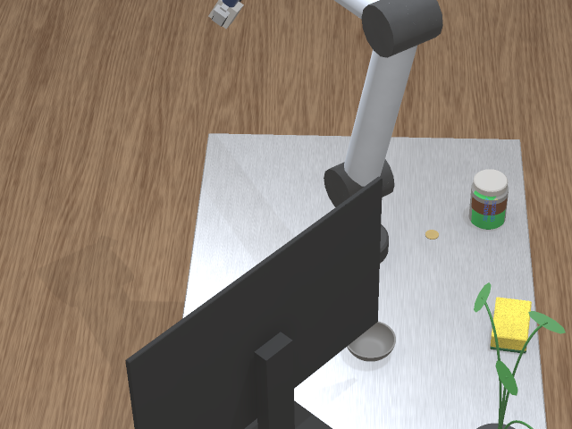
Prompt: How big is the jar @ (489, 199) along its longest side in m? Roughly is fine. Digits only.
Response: 0.1

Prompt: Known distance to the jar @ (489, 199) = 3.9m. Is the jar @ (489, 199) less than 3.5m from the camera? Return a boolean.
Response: false

